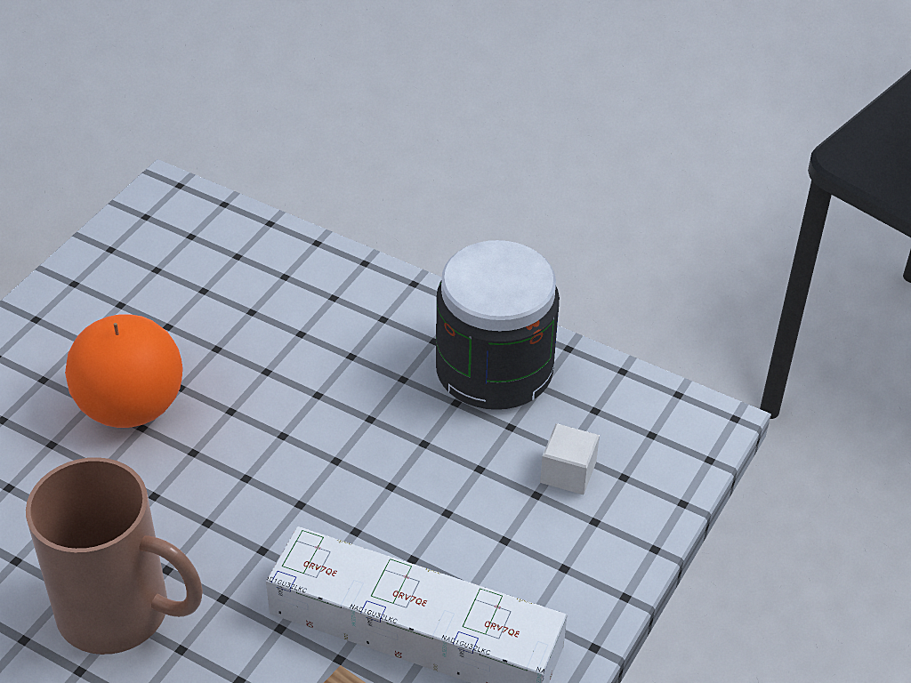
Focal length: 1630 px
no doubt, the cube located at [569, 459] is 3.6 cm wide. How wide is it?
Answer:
It's 3.6 cm, as stated.
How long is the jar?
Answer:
12.3 cm end to end.
